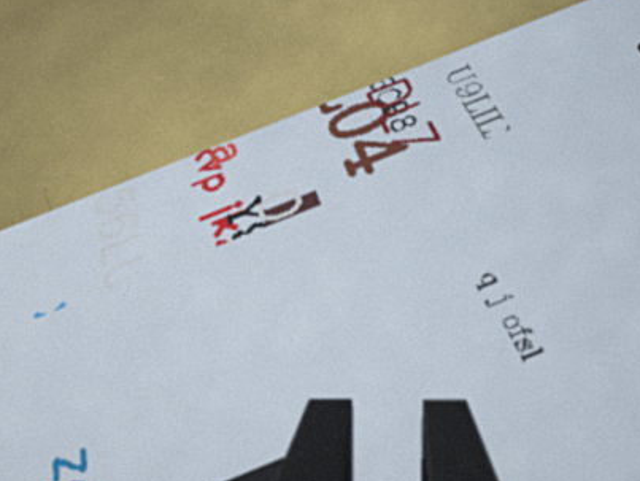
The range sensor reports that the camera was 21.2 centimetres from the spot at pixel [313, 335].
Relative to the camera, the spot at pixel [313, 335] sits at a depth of 21.2 centimetres.
